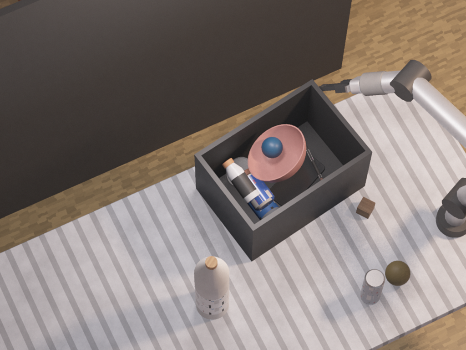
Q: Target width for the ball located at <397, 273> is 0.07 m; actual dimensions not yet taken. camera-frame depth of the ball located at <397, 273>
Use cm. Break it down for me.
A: Physical span ≈ 6.5 cm
Edge pixels: (385, 273), (410, 273)
Span in pixels = 410 − 385 = 25 px
Focal length ≈ 1460 px
Distance = focal length × physical span ÷ span in pixels = 1460 × 6.5 ÷ 25 = 379.6 cm
